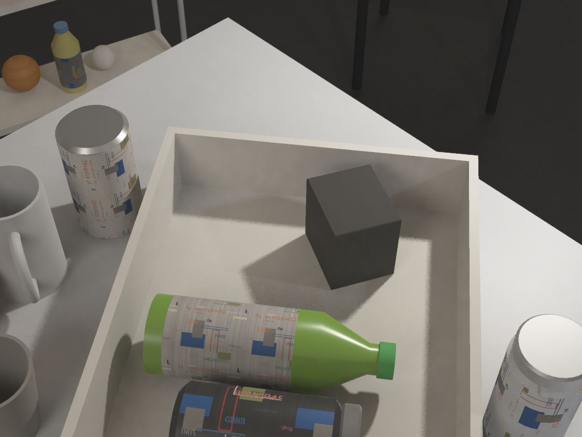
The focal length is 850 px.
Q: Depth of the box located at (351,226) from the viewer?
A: Approximately 73.6cm
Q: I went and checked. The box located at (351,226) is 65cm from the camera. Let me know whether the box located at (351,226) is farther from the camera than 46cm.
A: Yes
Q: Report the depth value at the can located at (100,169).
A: Approximately 66.8cm
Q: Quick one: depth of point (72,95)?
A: Approximately 170.2cm
